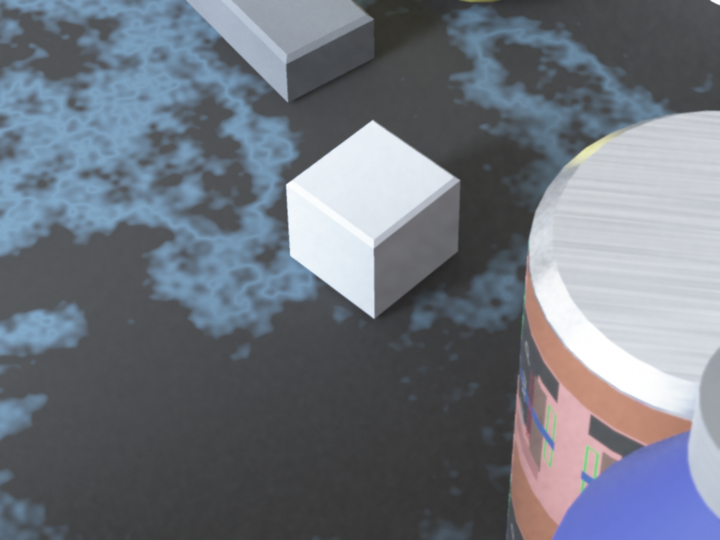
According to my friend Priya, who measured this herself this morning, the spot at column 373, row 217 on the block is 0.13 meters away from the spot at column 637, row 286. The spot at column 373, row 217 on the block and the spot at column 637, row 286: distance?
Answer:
0.13 meters
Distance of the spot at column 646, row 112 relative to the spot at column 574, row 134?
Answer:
0.021 meters
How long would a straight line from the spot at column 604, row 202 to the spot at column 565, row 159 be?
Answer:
0.159 meters
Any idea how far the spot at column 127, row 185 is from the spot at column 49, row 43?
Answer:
0.058 meters
